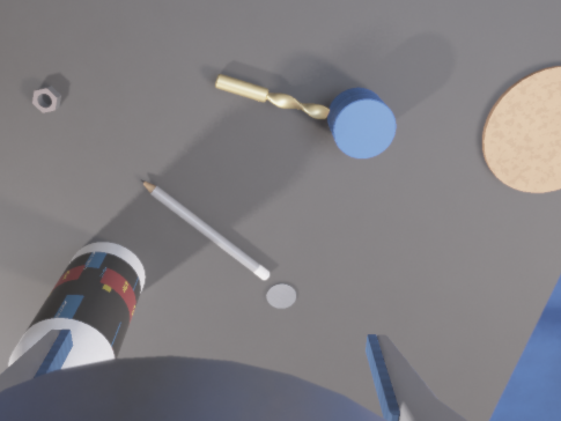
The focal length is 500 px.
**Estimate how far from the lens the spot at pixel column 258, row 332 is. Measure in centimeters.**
approx. 44.6 centimetres

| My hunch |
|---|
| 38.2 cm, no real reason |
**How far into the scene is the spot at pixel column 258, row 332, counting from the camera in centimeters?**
approx. 44.6 centimetres

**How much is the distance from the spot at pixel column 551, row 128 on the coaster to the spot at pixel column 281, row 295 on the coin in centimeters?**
approx. 24.1 centimetres

